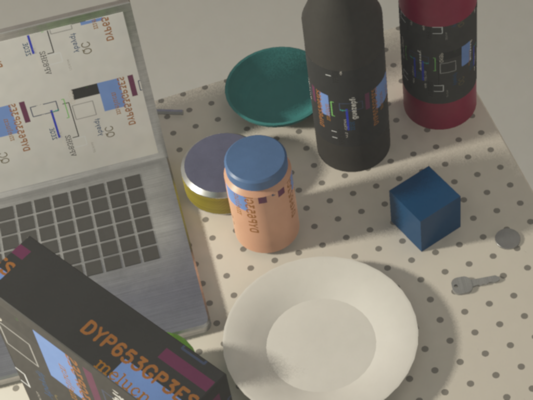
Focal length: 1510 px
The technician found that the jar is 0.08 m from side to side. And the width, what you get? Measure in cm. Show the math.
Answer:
Real size = 8.0 cm (your figure)
Answer: 8.0 cm
